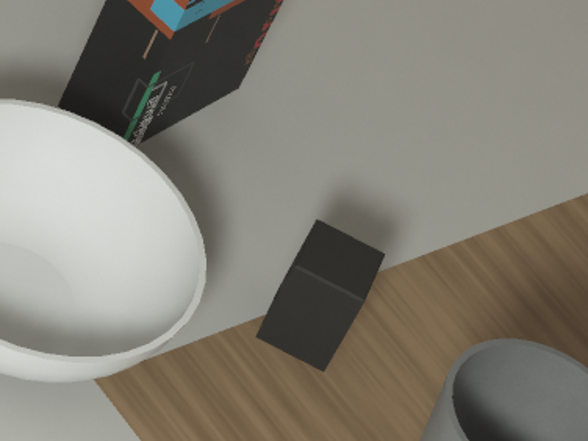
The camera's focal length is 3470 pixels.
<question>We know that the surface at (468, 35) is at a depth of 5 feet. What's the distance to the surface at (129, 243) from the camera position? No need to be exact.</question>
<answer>About 4 feet</answer>
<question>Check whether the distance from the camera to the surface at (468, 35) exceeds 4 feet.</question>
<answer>Yes</answer>
